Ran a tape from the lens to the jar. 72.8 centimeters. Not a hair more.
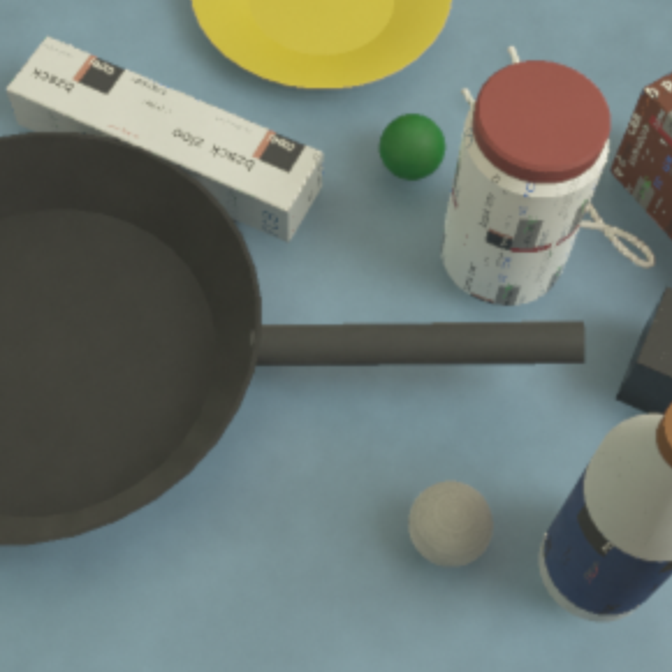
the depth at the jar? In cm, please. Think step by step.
Distance = 72.8 cm (from the question)
So the depth is 72.8 cm.
